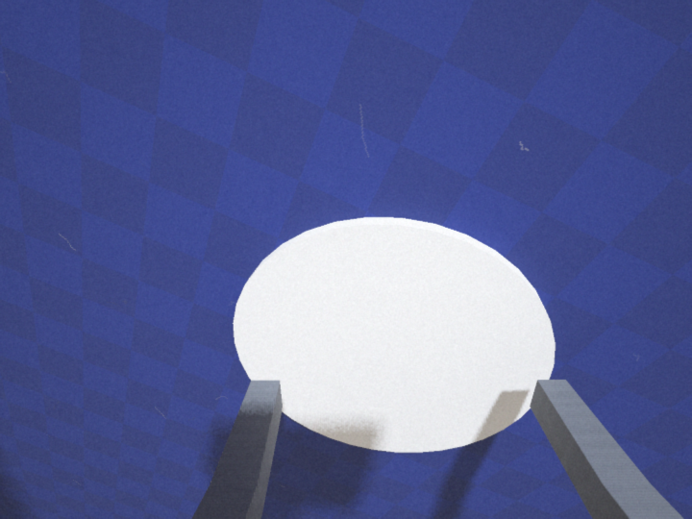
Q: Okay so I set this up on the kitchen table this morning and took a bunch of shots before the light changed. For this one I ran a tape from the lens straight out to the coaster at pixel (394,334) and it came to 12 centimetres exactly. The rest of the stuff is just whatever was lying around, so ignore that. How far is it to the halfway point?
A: 6 centimetres
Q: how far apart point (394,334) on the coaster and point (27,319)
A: 14.6 centimetres
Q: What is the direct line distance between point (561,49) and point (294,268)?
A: 8.2 centimetres
